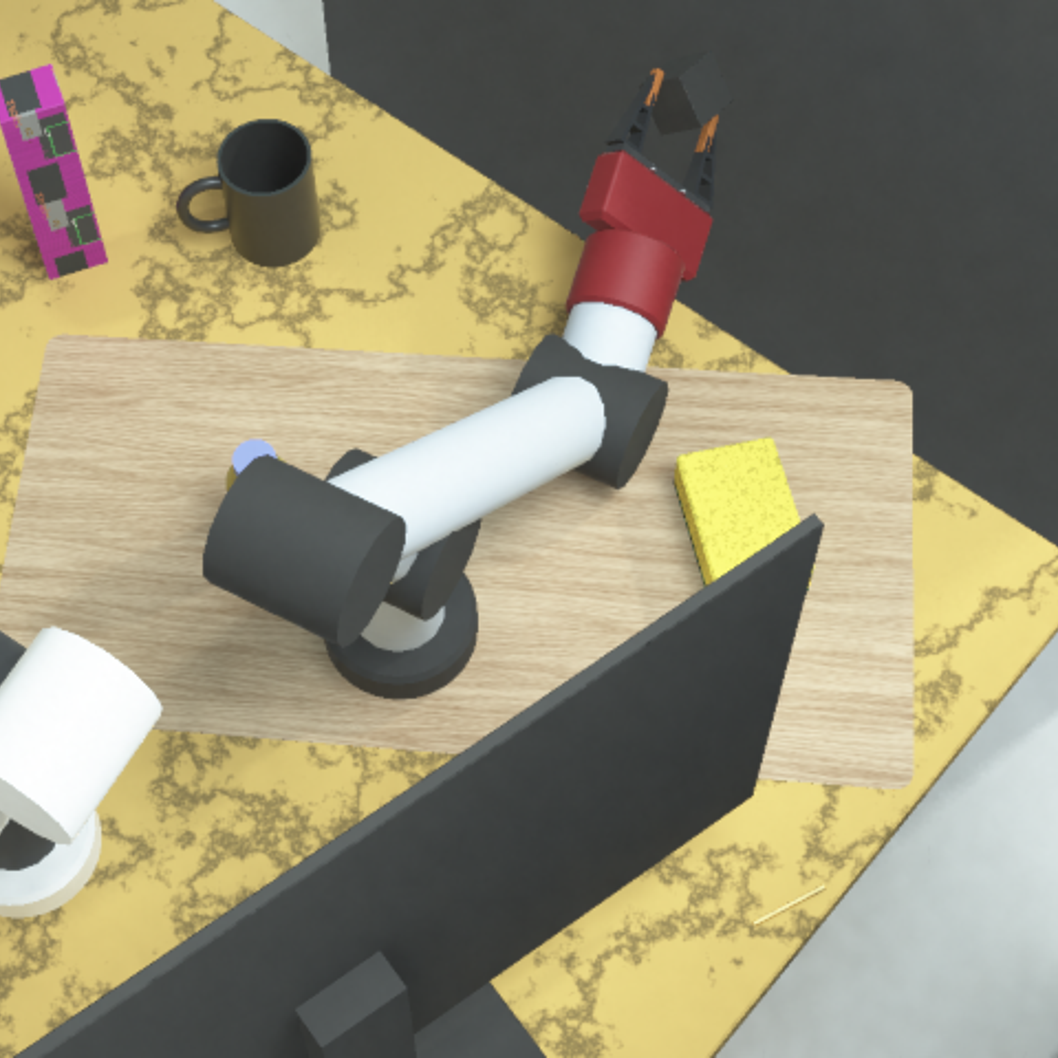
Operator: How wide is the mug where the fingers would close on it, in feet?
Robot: 0.3 feet
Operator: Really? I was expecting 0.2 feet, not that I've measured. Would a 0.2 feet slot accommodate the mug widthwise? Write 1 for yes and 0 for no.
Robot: 0
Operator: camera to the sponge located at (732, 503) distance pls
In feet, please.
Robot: 5.2 feet
